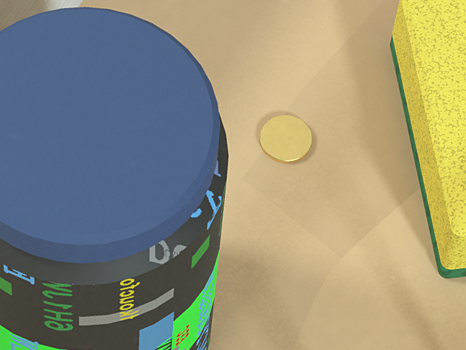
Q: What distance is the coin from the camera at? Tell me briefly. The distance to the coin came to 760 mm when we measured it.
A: In camera coordinates, the coin has a depth of 760 mm.
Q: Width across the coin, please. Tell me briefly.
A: Width-wise, the coin comes in at 18 mm.
